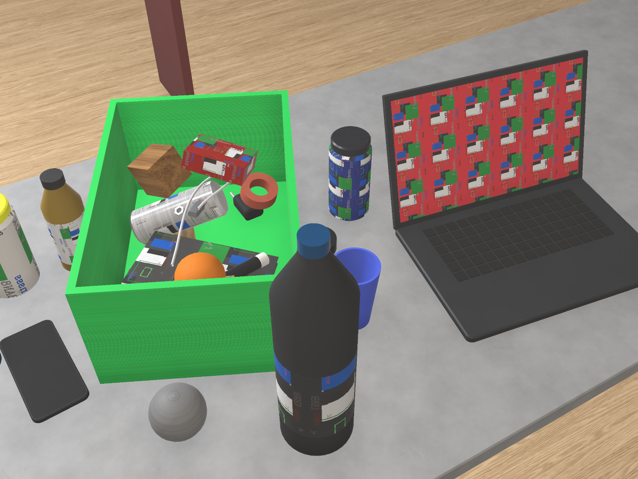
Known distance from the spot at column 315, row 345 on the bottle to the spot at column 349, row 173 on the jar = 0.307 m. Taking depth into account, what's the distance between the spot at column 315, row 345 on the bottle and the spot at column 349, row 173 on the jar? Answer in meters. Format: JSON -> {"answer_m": 0.307}
